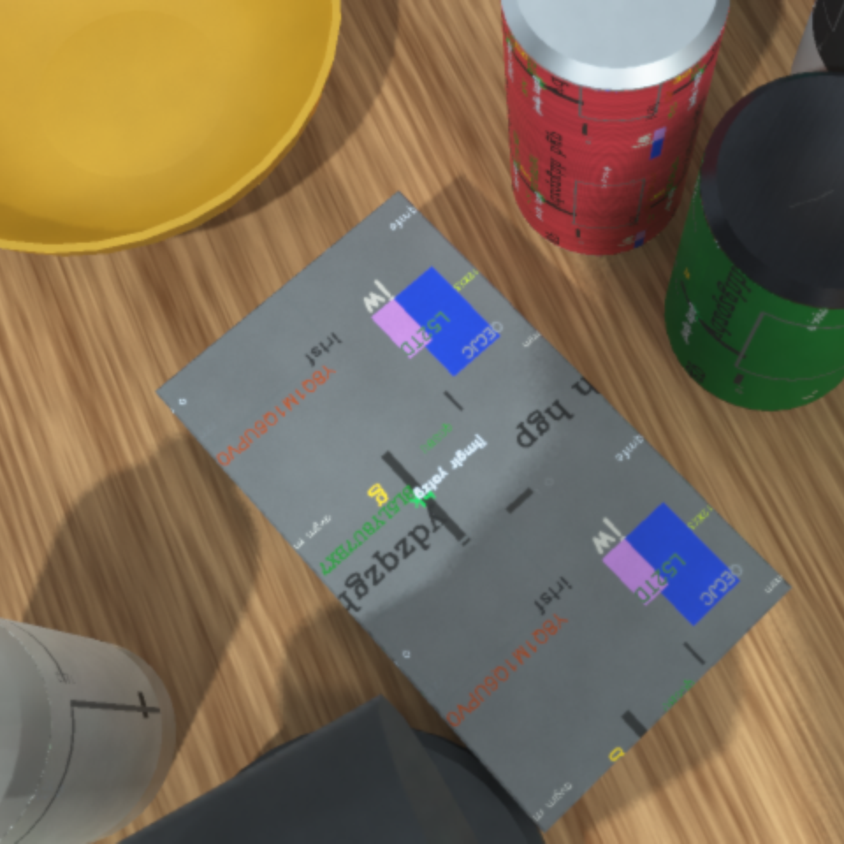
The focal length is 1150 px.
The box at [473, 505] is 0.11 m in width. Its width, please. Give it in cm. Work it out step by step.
True span ≈ 11.0 cm (given)
There's nothing to calculate: the width is 11.0 cm.
